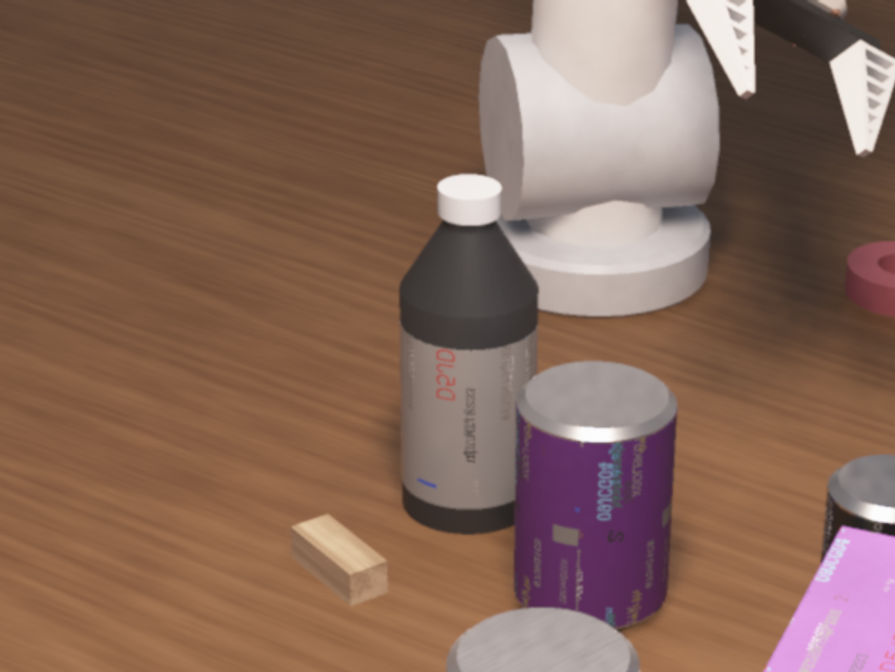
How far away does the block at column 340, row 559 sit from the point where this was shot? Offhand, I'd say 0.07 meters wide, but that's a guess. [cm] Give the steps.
True size ≈ 2.6 cm
Edge pixels: (322, 581), (356, 538)
Size in the image = √((356 − 322)² + (581 − 538)²) = 55 px
Focal length ≈ 2370 px
Distance from the camera = focal length × true size / size in the image = 2370 × 2.6 / 55 = 112.0 cm
